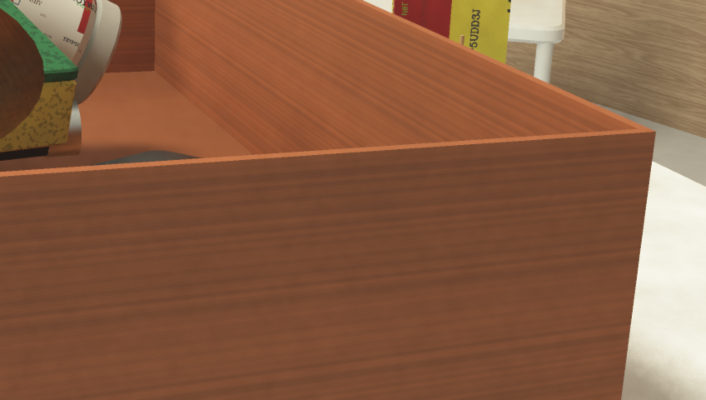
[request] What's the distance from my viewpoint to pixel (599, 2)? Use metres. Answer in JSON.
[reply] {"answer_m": 3.621}
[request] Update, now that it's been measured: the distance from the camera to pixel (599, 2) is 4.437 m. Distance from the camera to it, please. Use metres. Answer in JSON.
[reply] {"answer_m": 4.437}
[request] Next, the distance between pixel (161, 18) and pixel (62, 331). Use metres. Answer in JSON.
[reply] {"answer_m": 0.746}
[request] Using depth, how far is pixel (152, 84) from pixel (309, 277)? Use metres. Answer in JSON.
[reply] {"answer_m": 0.699}
